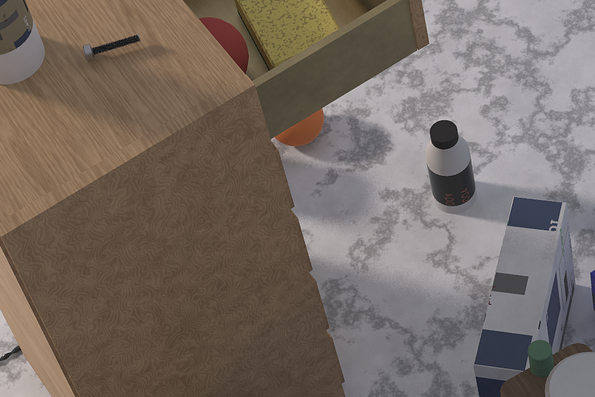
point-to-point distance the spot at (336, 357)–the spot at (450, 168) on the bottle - 0.25 meters
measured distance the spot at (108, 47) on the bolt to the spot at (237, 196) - 0.18 meters
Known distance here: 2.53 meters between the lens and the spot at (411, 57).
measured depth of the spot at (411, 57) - 2.53 meters
